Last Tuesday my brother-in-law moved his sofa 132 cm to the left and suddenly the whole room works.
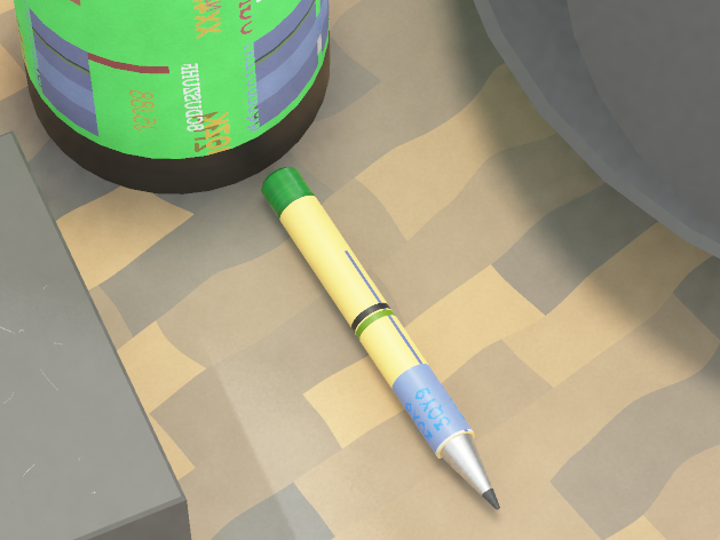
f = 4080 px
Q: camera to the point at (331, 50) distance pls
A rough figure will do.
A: 89 cm
